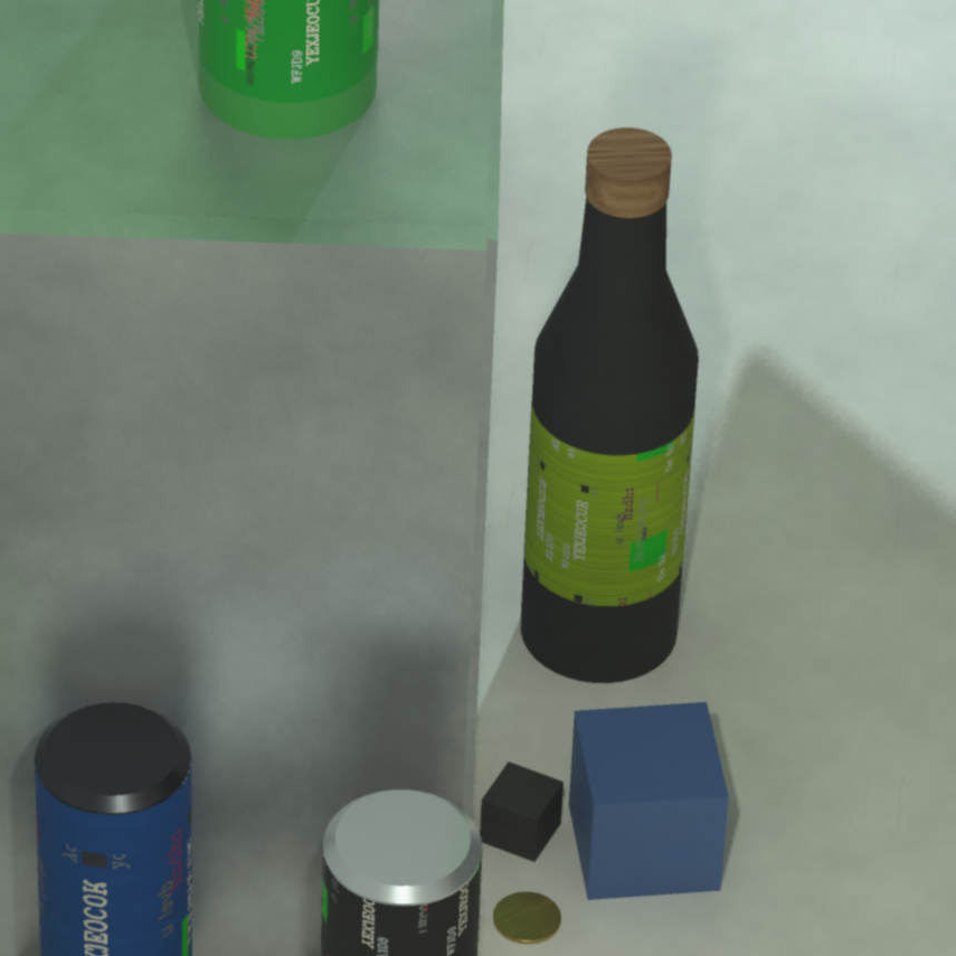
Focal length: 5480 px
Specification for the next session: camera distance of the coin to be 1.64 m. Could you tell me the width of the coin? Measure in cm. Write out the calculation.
Depth: about 197.5 cm
Edge pixels: (493, 917), (560, 917)
Size in pixels = 560 - 493 = 67 px
True size = depth * size in pixels / focal length = 197.5 * 67 / 5480 = 2.4 cm
